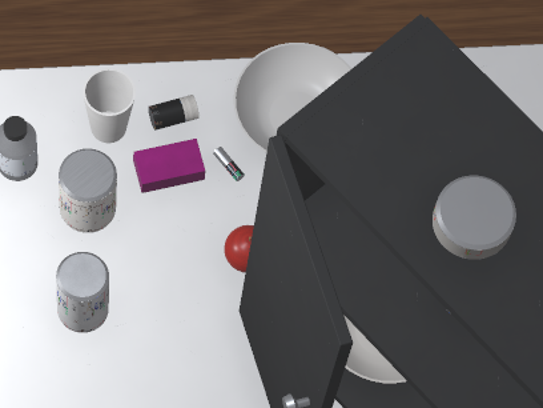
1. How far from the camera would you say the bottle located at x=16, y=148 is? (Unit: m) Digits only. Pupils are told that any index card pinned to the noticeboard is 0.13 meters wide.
2.92
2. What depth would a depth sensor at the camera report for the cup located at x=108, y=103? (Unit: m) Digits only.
3.03
